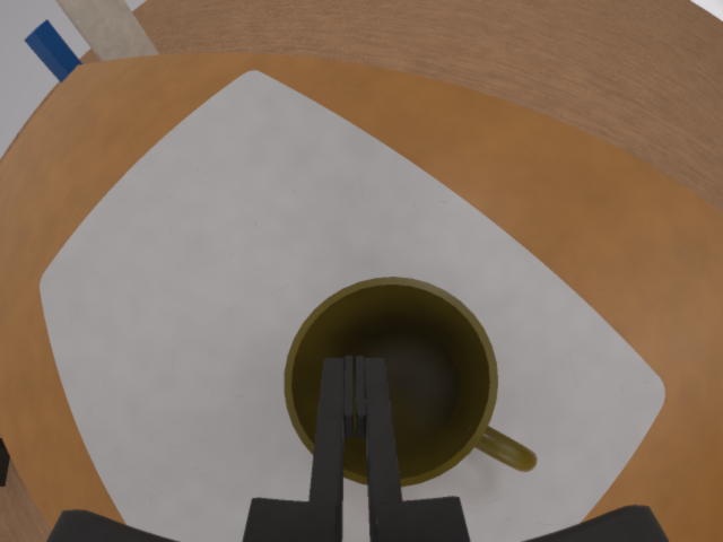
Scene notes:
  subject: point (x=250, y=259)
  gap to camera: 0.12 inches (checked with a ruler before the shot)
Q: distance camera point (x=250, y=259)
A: That 0.12 inches doesn't fit this picture. I'd estimate 9.1 inches.
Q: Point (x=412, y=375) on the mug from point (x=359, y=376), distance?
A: Roughly 4 inches.
